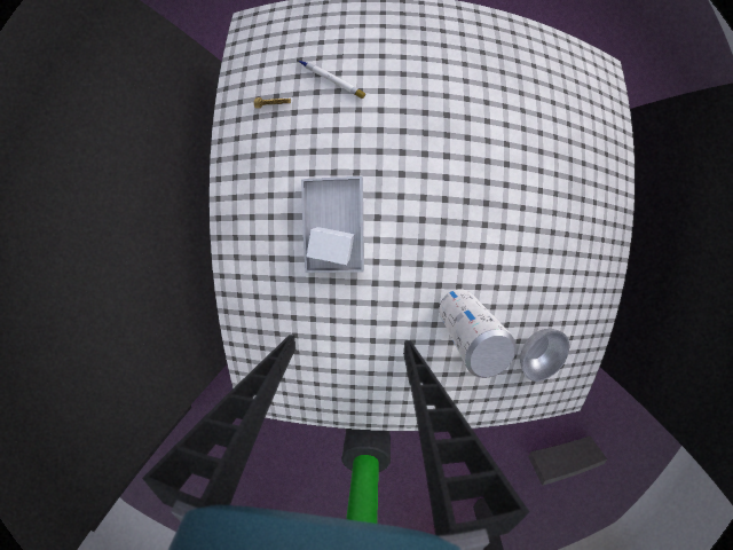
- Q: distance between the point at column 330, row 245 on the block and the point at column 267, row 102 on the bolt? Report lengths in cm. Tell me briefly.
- Roughly 21.2 cm in a straight line.
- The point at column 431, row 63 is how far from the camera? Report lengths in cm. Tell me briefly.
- Approximately 27.9 cm.
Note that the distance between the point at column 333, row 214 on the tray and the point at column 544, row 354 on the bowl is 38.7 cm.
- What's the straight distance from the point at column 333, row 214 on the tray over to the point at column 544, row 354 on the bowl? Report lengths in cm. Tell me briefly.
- I get 38.7 cm.
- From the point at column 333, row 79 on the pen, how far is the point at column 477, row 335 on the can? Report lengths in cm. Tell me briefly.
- It comes to 33.8 cm.
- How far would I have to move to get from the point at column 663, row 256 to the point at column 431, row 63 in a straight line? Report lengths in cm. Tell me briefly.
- It comes to 64.1 cm.
